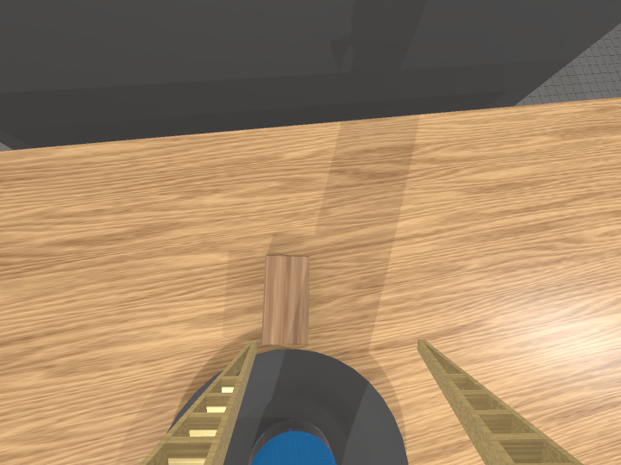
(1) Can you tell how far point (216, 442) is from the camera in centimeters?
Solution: ~7 cm.
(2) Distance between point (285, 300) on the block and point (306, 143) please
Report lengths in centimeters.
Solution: ~20.1 cm.
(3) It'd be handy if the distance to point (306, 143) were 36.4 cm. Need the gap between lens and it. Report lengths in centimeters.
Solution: ~37.1 cm.
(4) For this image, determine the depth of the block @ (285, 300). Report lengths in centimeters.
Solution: ~30 cm.
